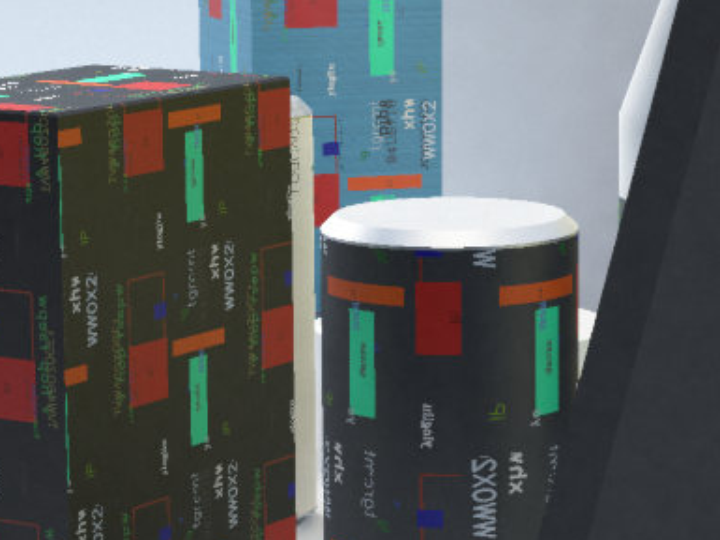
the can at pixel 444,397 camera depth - 89.2 cm
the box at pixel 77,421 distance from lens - 73.4 cm
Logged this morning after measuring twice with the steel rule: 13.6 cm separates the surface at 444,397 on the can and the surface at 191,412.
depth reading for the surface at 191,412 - 76.8 cm
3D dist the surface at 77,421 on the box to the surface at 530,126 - 561.8 cm
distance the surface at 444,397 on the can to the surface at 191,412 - 13.6 cm
